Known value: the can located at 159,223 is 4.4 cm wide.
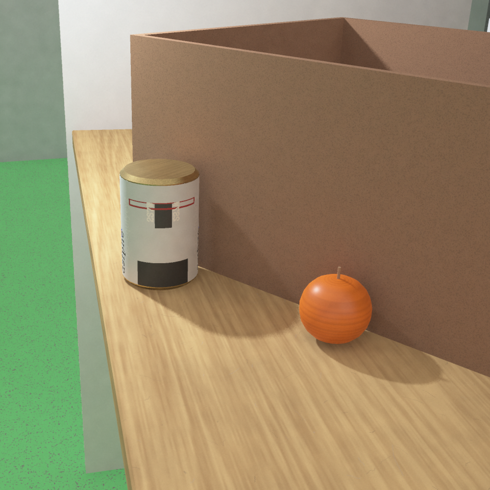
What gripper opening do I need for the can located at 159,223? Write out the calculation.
True size = 4.4 cm, as given
So the width is 4.4 cm.
